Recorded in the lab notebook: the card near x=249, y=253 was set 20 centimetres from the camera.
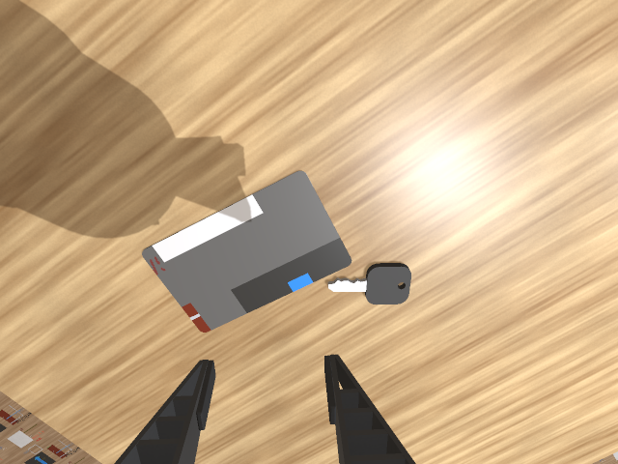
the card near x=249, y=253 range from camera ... 20 centimetres
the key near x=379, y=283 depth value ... 21 centimetres
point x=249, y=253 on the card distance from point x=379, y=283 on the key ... 6 centimetres
